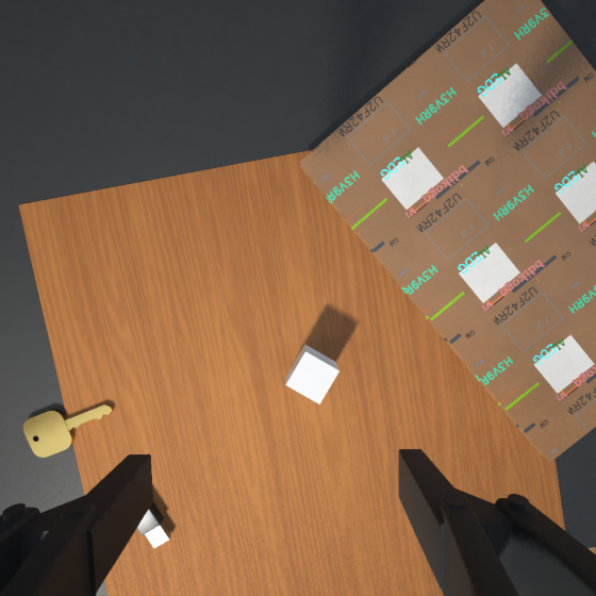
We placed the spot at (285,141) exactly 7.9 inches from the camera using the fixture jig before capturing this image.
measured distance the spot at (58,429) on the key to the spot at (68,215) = 4.6 inches
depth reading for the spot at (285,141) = 7.9 inches
